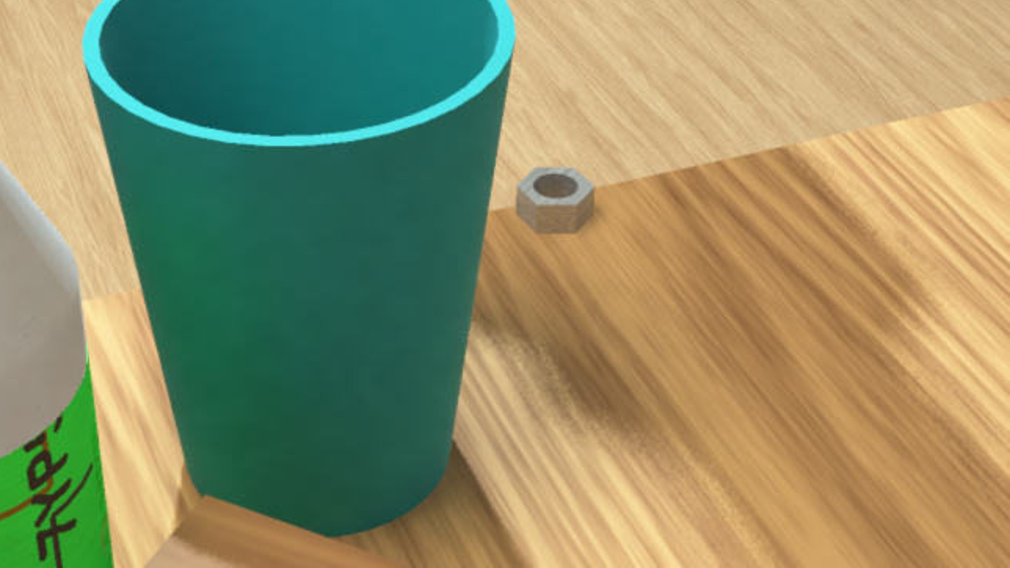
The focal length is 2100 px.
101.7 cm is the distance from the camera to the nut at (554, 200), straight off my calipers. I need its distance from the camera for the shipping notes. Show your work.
Distance from the camera = 101.7 cm, as given
Answer: 101.7 cm
